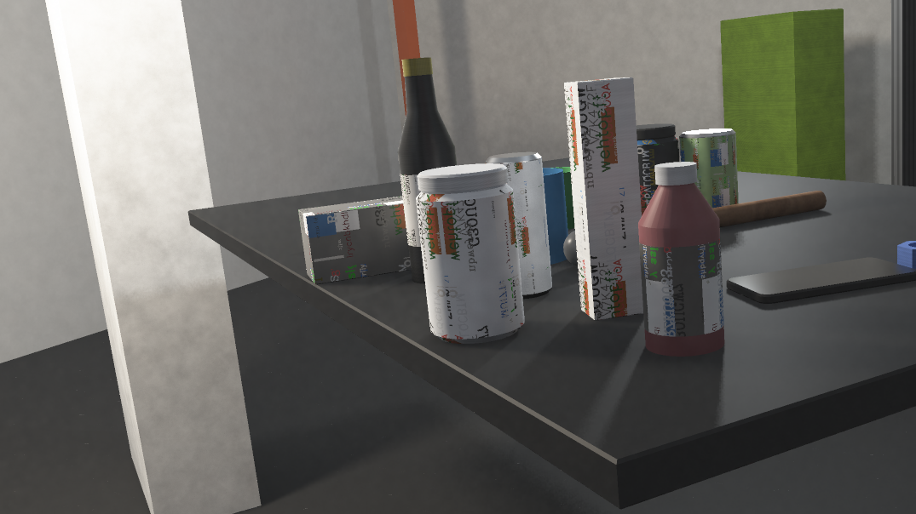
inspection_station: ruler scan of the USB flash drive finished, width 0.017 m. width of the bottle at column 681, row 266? 0.057 m, roughly.
